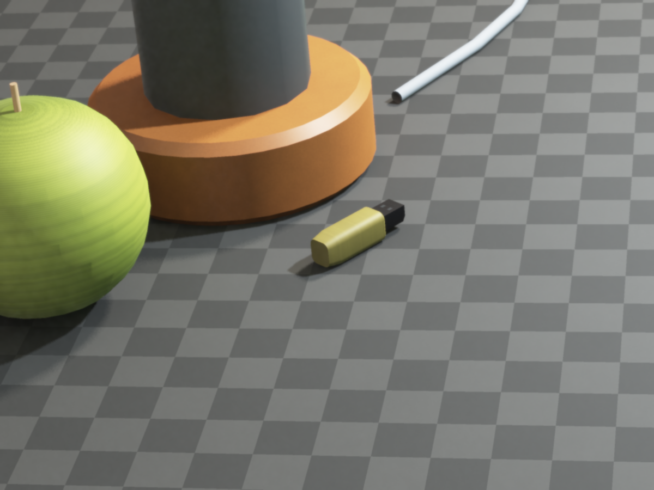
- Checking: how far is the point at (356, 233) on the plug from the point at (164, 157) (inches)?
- 3.1 inches.
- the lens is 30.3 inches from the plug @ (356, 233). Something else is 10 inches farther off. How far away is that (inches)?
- 40.3 inches.
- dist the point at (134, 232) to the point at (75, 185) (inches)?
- 1.2 inches.
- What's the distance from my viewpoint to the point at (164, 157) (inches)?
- 31.1 inches.
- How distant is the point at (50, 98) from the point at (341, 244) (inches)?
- 4.6 inches.
